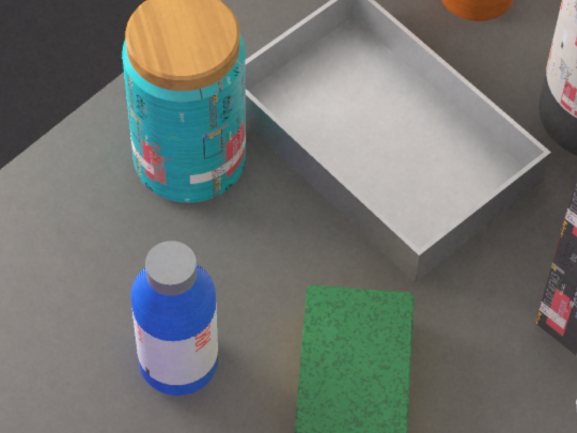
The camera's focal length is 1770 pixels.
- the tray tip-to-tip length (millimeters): 198
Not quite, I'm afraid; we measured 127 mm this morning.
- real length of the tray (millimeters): 127
